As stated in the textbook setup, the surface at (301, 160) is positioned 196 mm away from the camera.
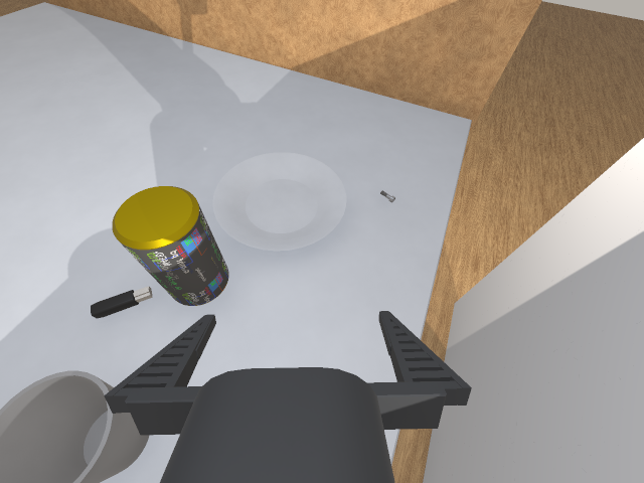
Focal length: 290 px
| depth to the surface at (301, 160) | 196 mm |
